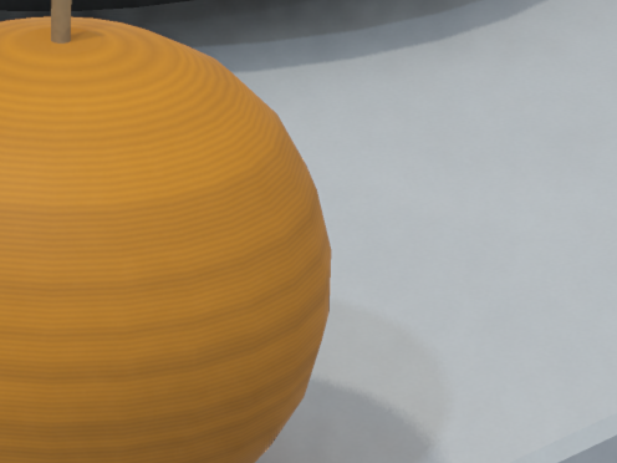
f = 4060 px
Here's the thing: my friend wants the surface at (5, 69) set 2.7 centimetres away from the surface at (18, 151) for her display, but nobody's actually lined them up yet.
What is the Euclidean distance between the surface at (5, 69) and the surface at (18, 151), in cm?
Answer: 1.6
